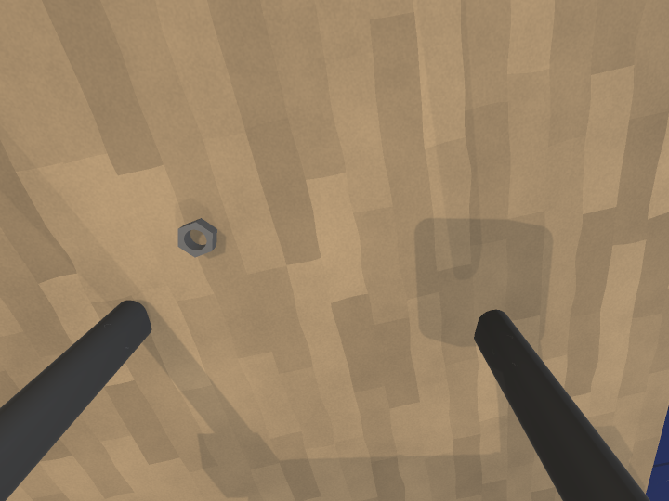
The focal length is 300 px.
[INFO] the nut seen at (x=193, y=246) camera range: 9.1 cm
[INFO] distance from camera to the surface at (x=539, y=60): 8.4 cm
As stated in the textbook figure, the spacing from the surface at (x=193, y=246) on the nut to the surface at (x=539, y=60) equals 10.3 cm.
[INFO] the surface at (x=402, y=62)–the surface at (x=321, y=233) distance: 4.8 cm
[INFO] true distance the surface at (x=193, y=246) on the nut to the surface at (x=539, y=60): 10.3 cm
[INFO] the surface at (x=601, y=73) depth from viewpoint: 7.9 cm
